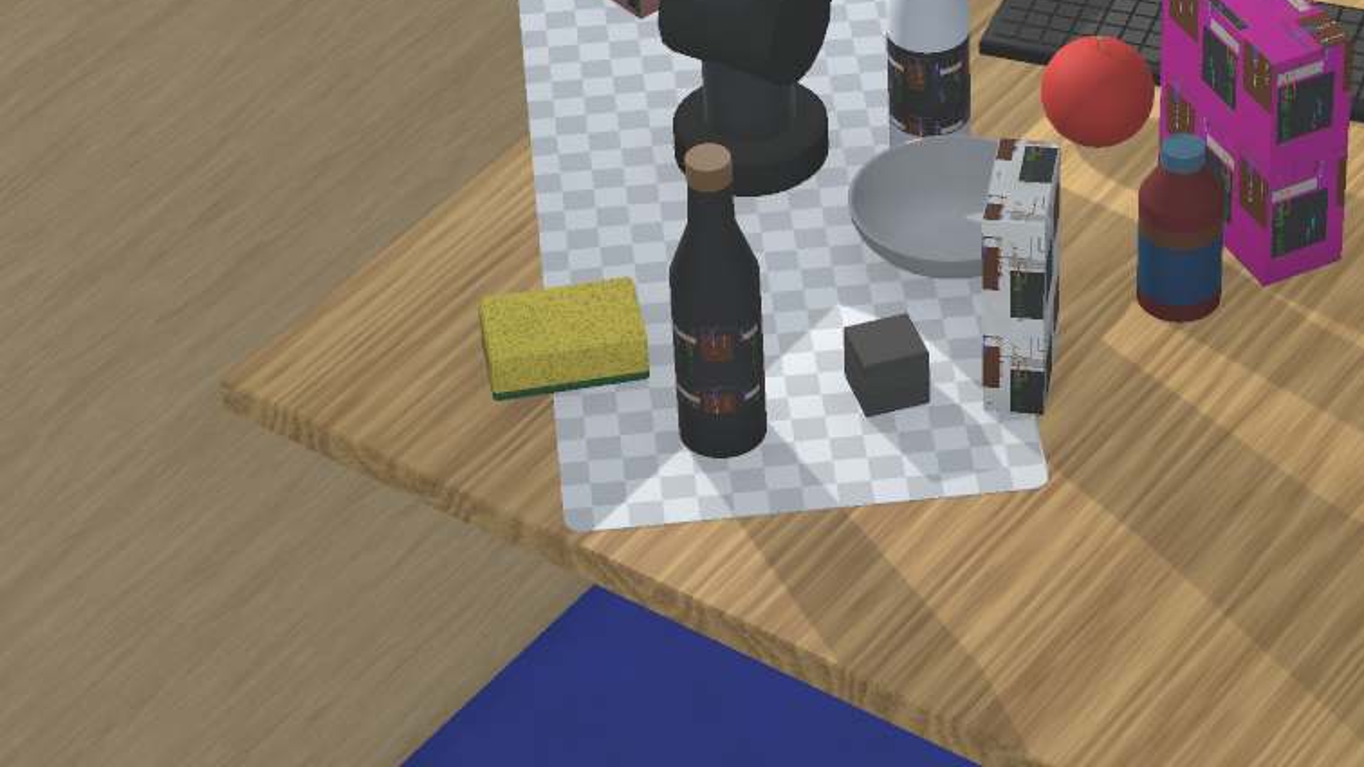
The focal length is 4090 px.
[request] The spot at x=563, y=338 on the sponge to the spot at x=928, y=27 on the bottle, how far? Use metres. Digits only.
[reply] 0.35
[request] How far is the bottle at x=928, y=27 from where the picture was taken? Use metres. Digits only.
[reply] 2.93
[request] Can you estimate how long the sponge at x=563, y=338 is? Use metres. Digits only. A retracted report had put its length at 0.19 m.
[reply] 0.11
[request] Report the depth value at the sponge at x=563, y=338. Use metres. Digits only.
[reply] 2.81
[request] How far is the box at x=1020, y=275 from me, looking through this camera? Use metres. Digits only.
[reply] 2.72
